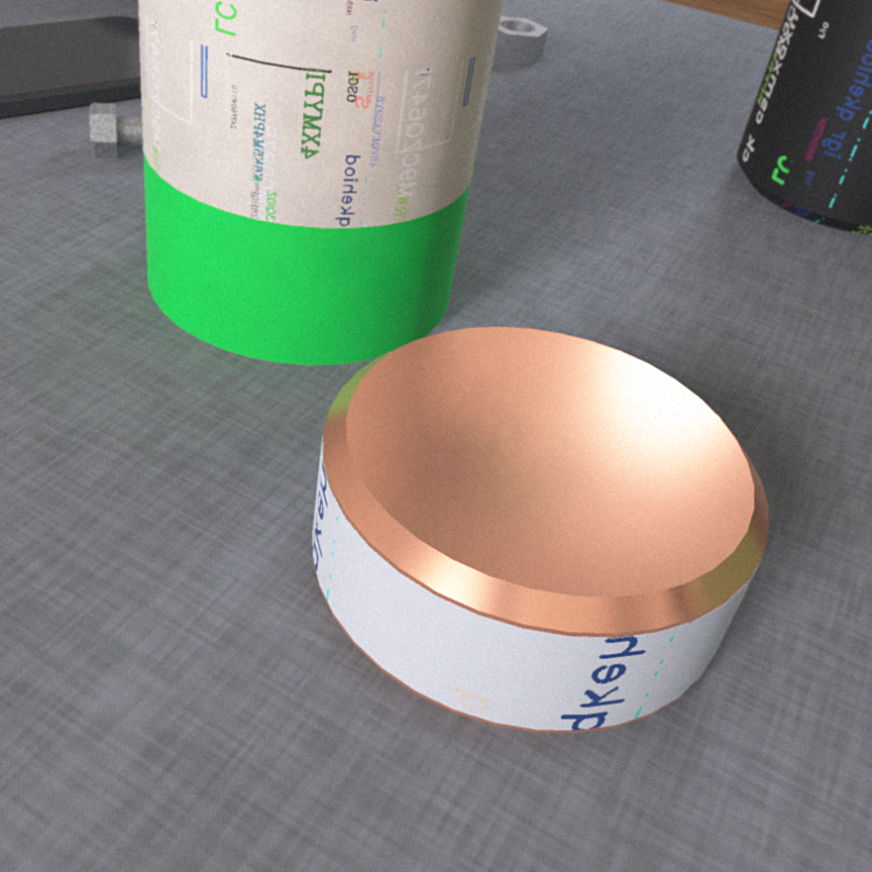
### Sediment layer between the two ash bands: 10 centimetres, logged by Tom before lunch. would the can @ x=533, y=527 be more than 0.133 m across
no

